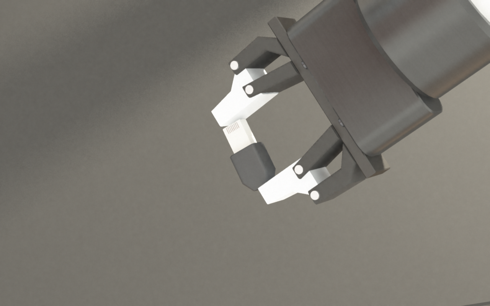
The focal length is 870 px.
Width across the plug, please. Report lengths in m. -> roughly 0.019 meters
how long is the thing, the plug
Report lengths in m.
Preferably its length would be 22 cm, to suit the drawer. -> roughly 0.036 meters
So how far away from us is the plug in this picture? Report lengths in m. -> roughly 0.449 meters
